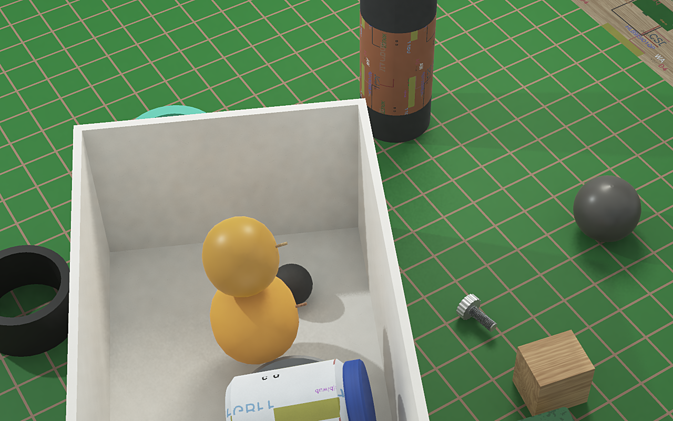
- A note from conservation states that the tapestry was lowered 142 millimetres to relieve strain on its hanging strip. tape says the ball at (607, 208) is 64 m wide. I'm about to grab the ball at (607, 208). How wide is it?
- That 64 m doesn't fit this picture. I'd estimate 64 millimetres.
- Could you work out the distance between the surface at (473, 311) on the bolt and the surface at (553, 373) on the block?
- Around 117 millimetres, point to point.
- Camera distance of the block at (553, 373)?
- I'd estimate 1072 millimetres.
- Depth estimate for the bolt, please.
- 1162 millimetres from the camera.
